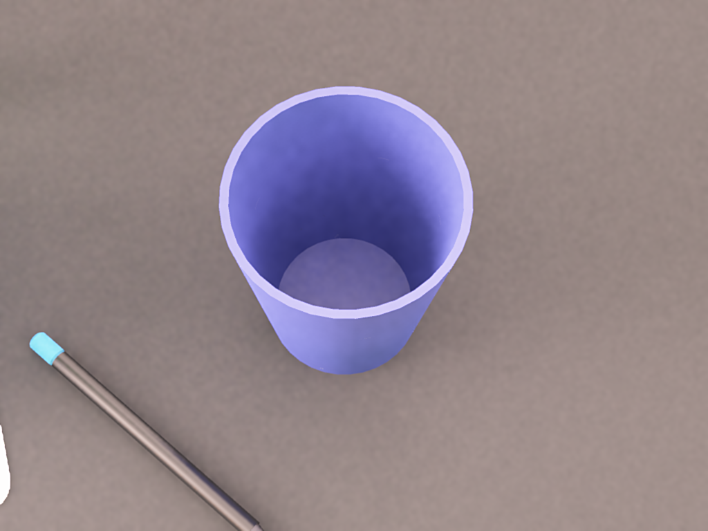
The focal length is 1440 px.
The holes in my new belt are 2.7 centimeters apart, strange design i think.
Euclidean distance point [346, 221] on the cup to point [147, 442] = 12 centimeters
